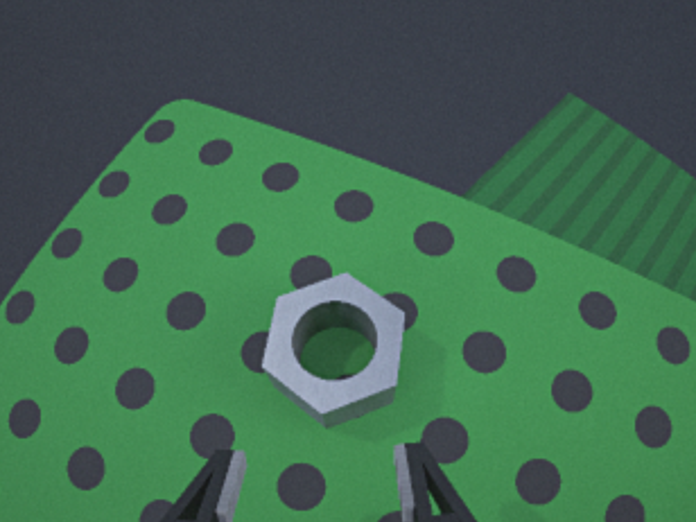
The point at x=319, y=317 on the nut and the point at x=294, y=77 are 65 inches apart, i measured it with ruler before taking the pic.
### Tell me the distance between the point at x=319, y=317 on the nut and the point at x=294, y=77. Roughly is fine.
65 inches.

